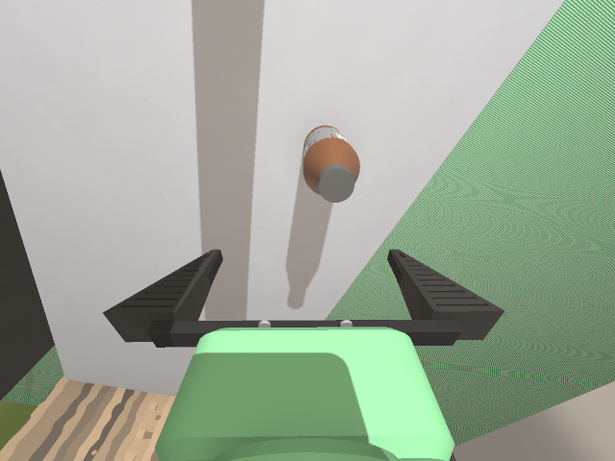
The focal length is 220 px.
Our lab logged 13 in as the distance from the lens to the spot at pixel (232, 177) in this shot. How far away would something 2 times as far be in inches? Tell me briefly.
Going by the figure you gave, it's 26 in.
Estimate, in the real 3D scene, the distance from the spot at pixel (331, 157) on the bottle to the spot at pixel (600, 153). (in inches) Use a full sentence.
Going straight from the spot at pixel (331, 157) on the bottle to the spot at pixel (600, 153) covers 76.5 in.
